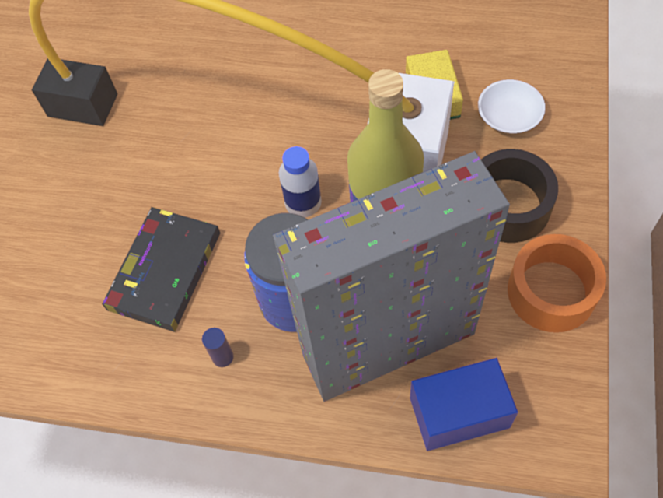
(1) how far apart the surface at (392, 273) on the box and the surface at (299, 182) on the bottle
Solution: 11.3 inches
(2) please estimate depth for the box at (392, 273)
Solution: 26.4 inches
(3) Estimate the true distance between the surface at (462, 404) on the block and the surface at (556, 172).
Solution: 13.6 inches
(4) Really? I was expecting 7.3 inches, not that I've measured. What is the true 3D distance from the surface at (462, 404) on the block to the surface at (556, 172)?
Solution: 13.6 inches
